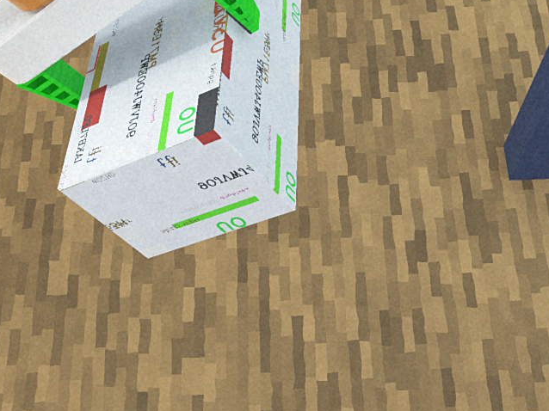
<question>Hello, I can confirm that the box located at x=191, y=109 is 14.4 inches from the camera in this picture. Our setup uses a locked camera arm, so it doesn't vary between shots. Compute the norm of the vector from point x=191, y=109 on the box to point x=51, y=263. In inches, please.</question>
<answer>52.9</answer>
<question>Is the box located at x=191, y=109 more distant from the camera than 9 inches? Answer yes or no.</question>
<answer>Yes</answer>
